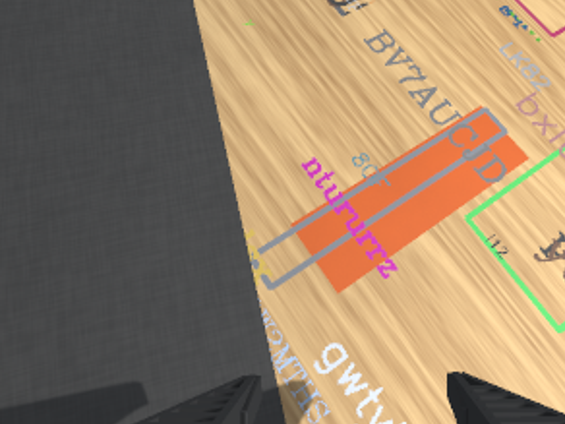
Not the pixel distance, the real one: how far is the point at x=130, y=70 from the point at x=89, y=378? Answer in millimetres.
140
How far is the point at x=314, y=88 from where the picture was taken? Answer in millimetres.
264
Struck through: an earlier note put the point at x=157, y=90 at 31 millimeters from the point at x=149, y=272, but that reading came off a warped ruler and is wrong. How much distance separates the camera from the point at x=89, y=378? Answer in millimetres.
218
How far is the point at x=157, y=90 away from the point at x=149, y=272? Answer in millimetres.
90
